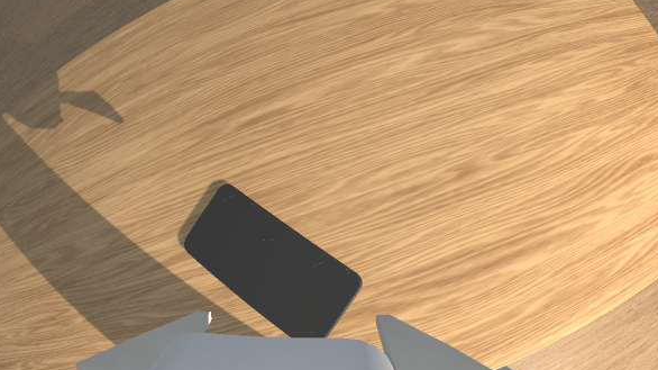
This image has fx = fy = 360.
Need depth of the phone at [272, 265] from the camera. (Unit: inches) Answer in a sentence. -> The phone at [272, 265] is at a depth of 11.6 in.
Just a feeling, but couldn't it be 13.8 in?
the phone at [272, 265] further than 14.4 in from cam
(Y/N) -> N.
